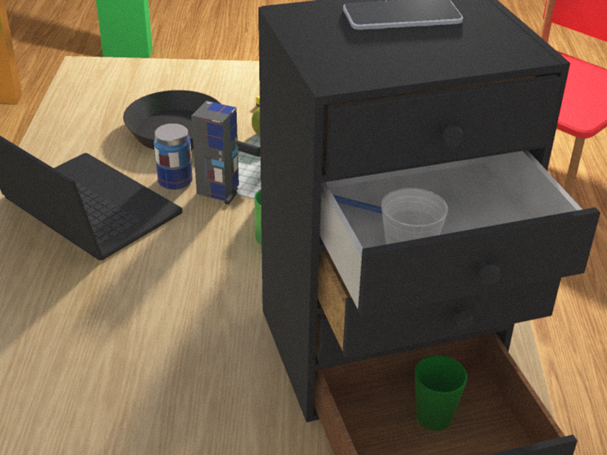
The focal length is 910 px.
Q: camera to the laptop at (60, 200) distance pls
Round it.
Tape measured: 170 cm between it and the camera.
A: 170 cm
